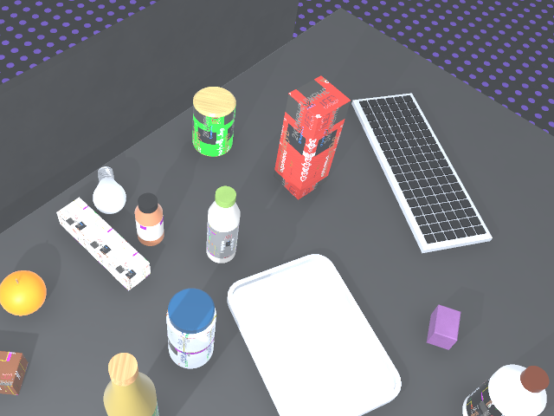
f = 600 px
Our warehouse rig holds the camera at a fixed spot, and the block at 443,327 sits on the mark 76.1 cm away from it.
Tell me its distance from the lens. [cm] 76.1 cm
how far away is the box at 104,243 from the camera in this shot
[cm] 77.4 cm
